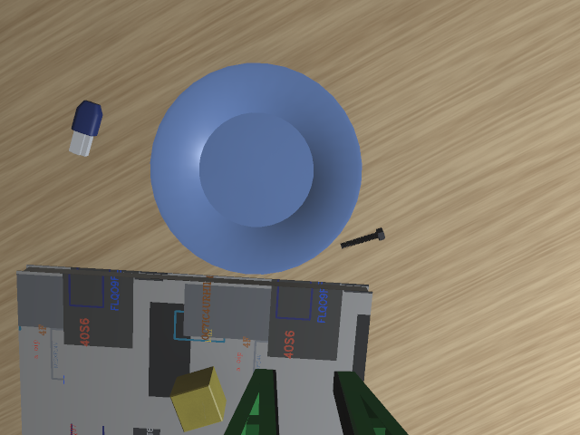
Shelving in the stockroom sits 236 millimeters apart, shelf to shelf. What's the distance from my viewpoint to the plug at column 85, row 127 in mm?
354 millimeters
